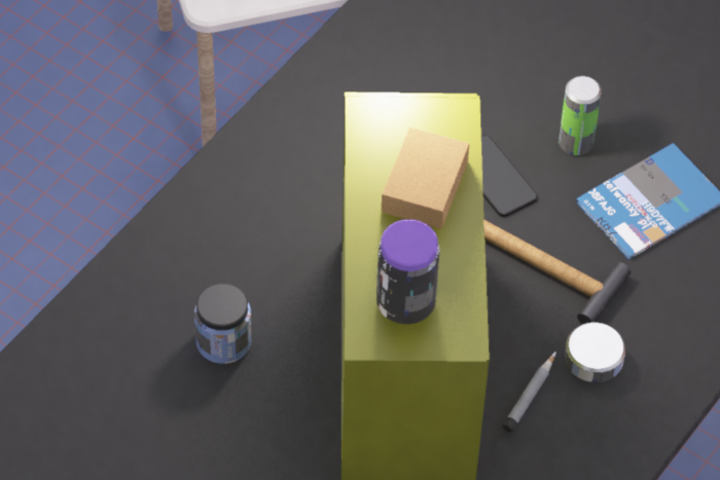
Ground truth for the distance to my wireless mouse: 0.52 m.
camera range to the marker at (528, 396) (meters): 3.58
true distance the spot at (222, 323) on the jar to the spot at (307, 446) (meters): 0.21
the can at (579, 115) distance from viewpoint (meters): 3.77
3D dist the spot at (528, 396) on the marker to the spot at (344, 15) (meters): 0.76
